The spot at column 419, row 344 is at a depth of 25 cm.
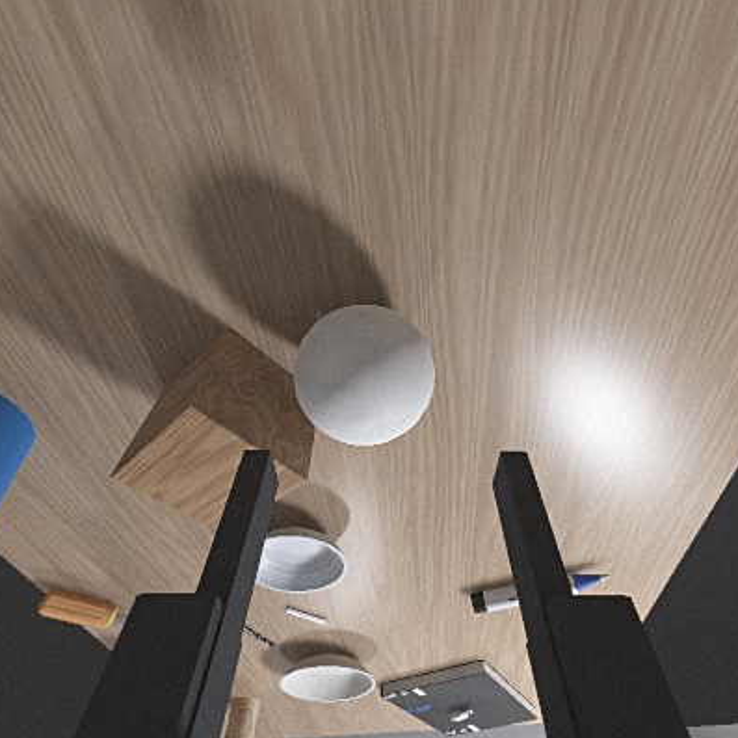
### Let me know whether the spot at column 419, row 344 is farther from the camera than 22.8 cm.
yes

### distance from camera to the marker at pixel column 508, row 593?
about 50 cm

